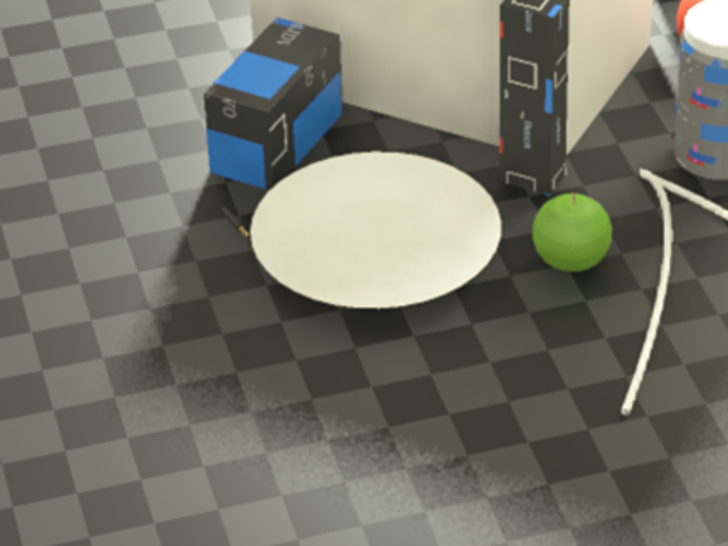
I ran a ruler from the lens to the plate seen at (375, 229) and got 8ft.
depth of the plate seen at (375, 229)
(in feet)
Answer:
It's 8ft away.
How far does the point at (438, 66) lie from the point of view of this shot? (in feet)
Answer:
The camera is 8ft from the point at (438, 66).
